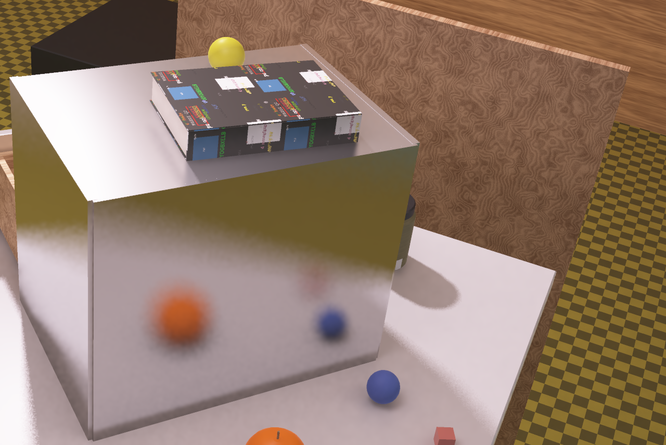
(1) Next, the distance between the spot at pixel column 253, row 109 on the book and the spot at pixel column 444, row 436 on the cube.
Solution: about 42.7cm
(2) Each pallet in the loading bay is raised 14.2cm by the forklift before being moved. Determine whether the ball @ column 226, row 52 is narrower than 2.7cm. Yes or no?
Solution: no
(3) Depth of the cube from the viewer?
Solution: about 118.5cm
